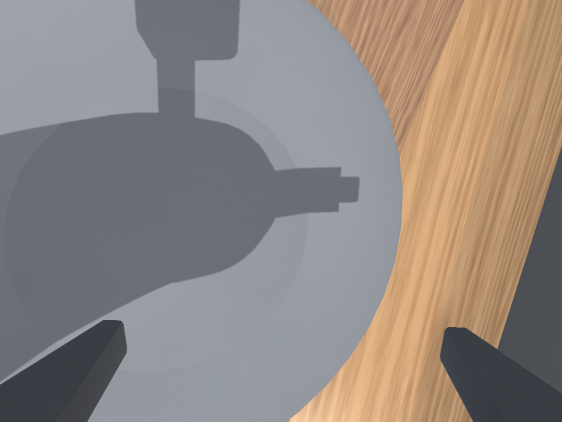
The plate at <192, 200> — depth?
0.201 m

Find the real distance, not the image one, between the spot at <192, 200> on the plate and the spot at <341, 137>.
0.088 m

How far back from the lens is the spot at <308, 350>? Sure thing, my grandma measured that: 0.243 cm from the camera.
Roughly 0.243 m. The 0.243 cm figure must have the wrong number or unit.

